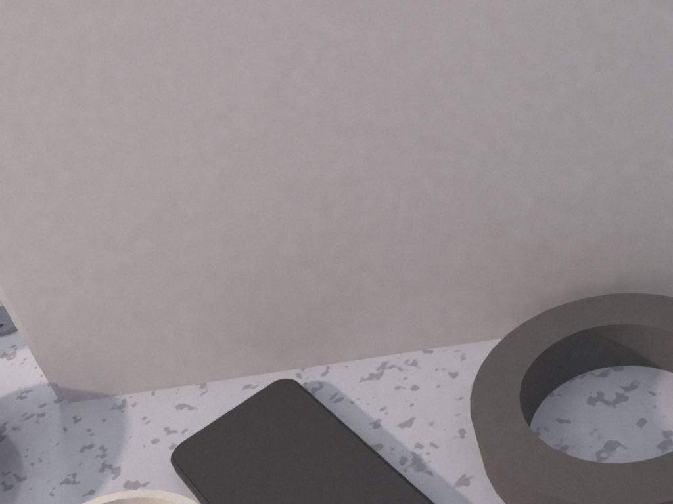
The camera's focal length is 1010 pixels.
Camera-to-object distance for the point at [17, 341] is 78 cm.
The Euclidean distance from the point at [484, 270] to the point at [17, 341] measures 38 cm.
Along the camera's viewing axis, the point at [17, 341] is 78 cm out.
